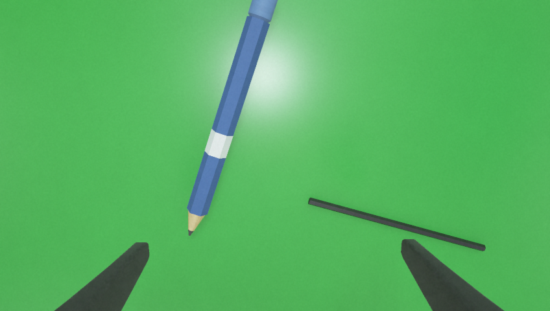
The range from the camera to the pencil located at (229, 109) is 13.5 cm.
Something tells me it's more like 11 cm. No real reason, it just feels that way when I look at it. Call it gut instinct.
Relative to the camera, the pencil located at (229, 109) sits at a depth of 13.5 cm.
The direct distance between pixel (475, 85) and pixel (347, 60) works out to 5.1 cm.
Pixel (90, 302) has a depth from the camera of 8.2 cm.
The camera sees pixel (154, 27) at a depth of 13.5 cm.
